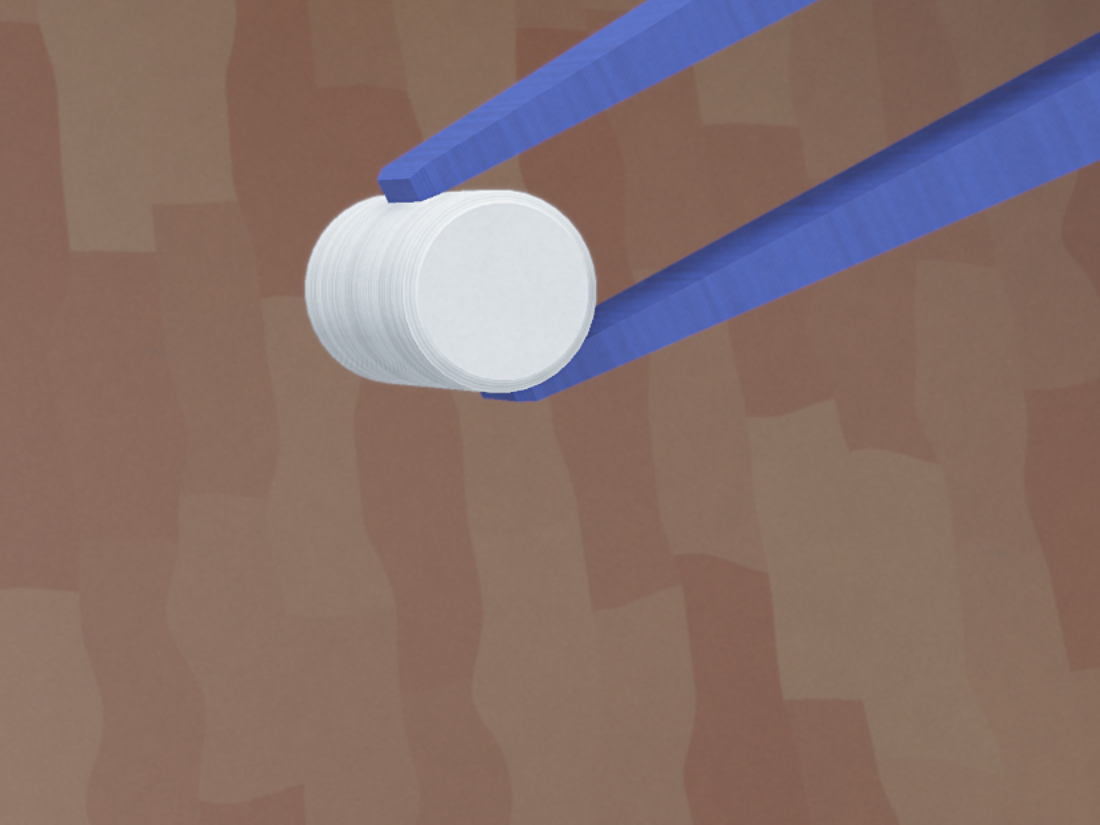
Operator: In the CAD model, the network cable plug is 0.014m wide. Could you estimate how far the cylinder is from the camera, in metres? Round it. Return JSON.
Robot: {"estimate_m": 0.48}
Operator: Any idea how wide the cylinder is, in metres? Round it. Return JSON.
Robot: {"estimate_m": 0.02}
